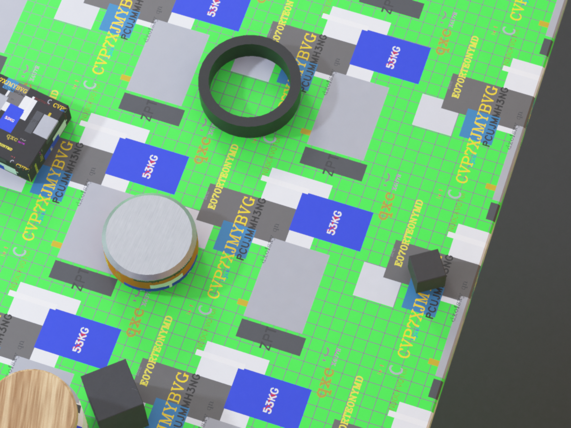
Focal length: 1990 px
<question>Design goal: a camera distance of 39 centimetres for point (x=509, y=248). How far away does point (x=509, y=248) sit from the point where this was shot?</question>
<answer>about 264 centimetres</answer>
